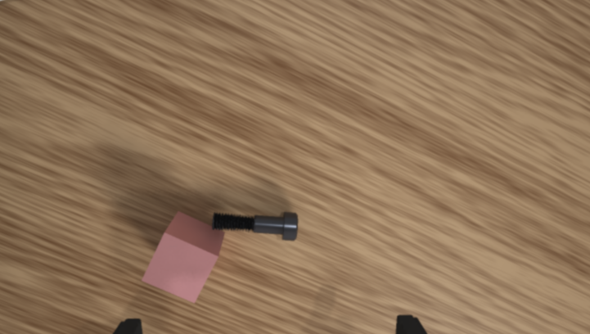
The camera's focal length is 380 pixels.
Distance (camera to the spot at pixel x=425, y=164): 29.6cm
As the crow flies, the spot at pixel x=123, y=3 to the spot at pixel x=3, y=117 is 12.2cm.
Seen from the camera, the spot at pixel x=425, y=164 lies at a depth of 29.6cm.
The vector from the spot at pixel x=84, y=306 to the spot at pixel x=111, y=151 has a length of 13.5cm.
